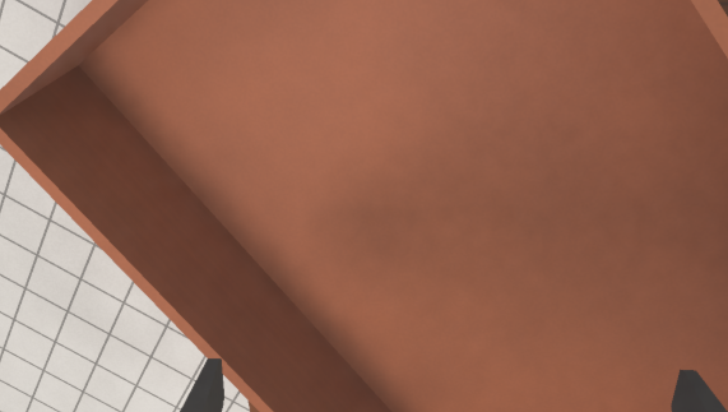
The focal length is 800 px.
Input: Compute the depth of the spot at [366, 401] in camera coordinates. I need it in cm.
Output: 25.1
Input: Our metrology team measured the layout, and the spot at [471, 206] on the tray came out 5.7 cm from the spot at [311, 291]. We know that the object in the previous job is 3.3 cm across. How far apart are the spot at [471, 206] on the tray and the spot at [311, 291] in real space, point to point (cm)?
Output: 5.7
